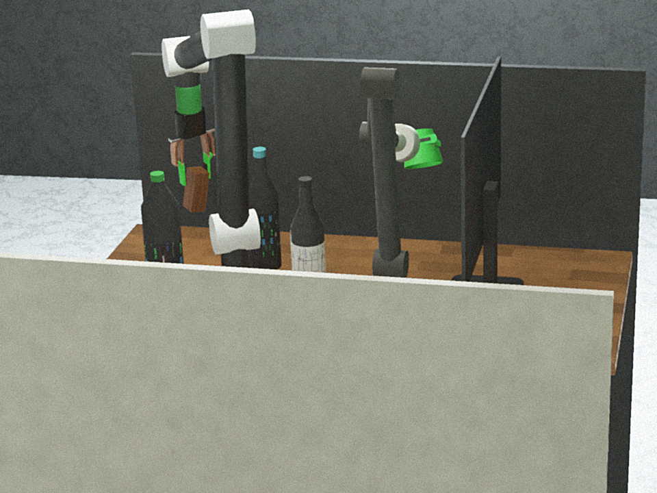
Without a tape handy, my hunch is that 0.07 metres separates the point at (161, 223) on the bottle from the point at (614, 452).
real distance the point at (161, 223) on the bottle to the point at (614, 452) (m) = 1.41
